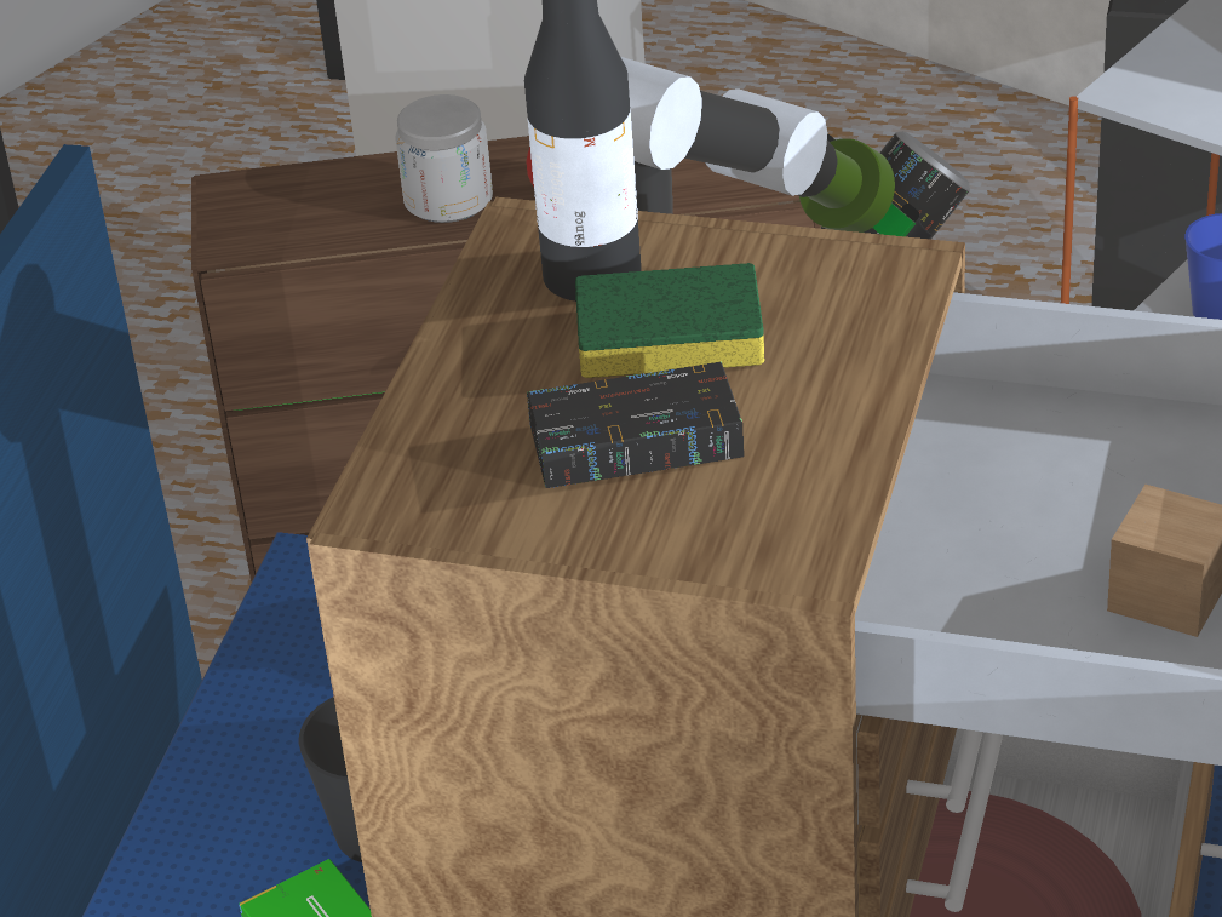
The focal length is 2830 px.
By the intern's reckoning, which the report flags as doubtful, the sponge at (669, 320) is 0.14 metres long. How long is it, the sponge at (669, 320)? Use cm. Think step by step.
Depth ≈ 162.8 cm
Edge pixels: (578, 327), (760, 313)
Size in pixels = sqrt((760 - 578)^2 + (327 - 313)^2) = 183 px
Physical size = depth * size in pixels / focal length = 162.8 * 183 / 2830 = 10.5 cm
